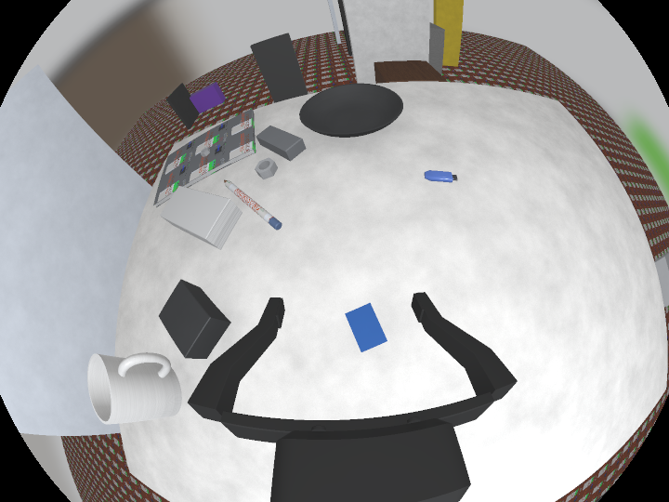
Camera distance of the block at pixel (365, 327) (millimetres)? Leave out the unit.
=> 160
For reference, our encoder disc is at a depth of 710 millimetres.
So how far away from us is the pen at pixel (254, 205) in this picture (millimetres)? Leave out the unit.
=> 256
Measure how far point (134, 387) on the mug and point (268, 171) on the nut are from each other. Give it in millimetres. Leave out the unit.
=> 298
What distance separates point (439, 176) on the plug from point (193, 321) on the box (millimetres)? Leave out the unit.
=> 302
